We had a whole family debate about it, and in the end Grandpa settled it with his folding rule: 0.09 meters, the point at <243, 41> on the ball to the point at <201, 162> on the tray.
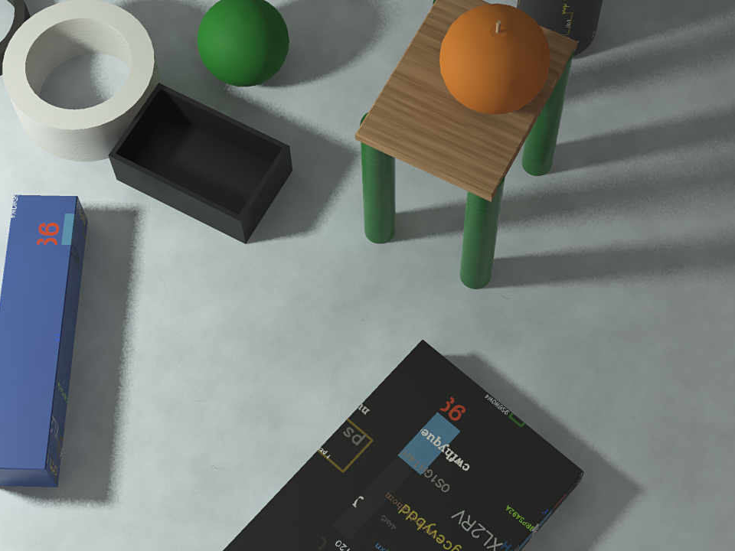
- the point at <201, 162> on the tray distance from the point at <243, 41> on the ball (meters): 0.09
